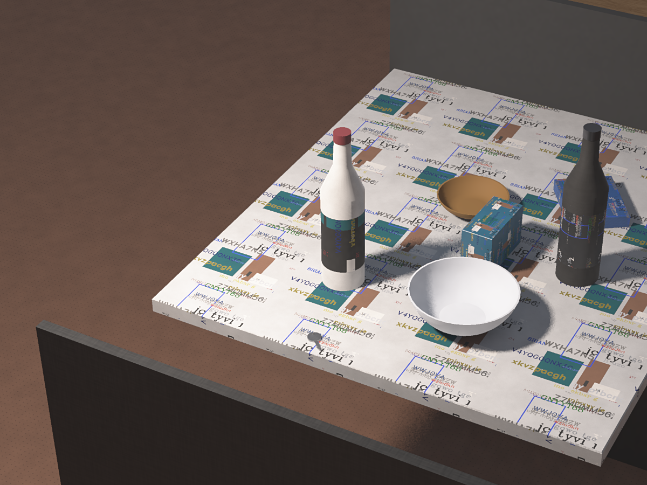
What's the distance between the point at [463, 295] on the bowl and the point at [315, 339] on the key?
28 cm
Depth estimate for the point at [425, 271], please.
255 cm, roughly.
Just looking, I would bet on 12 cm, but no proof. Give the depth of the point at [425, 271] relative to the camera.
Depth: 255 cm.
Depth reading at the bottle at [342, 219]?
Roughly 251 cm.
